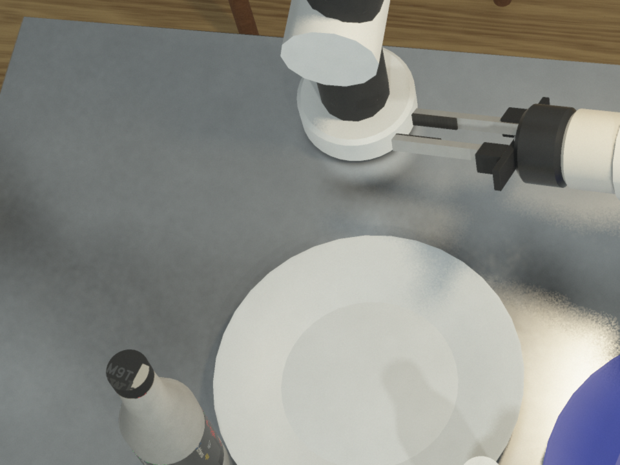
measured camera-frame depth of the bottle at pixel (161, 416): 111.3 cm.
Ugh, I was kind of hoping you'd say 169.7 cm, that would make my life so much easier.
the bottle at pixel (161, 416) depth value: 111.3 cm.
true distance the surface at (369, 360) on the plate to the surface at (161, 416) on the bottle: 23.7 cm.
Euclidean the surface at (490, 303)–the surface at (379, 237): 11.1 cm.
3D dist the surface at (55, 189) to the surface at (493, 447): 46.3 cm.
